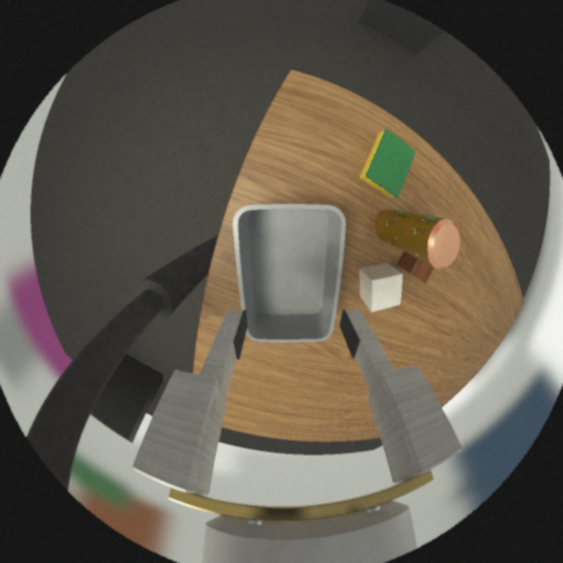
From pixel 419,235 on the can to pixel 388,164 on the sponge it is 12.5 centimetres.
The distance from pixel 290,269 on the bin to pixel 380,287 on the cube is 13.8 centimetres.
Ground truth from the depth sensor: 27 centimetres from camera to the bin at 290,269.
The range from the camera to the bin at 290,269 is 27 centimetres.
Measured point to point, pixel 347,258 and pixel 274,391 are 35 centimetres apart.
